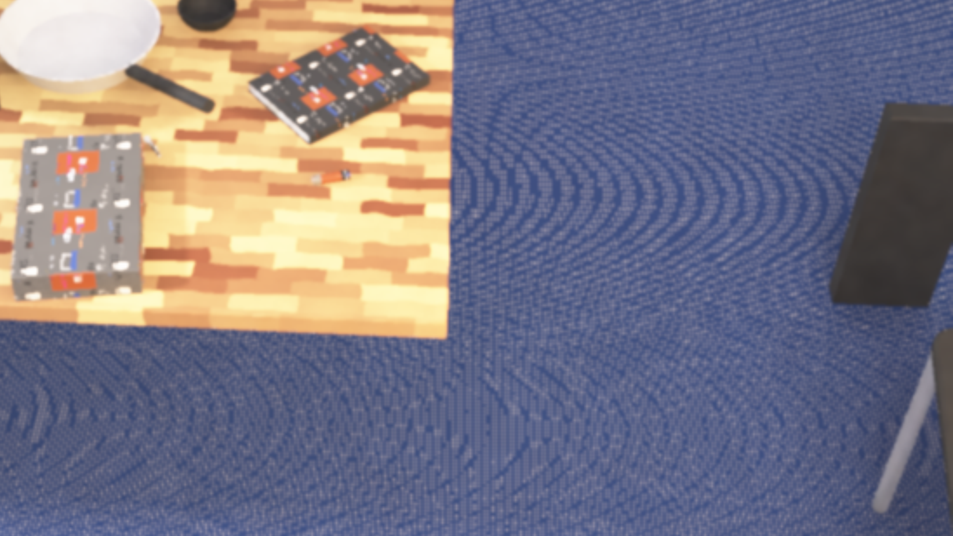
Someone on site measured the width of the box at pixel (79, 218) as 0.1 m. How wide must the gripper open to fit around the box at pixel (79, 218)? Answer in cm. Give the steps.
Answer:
True size = 10.0 cm, as given
There's nothing to calculate: the width is 10.0 cm.
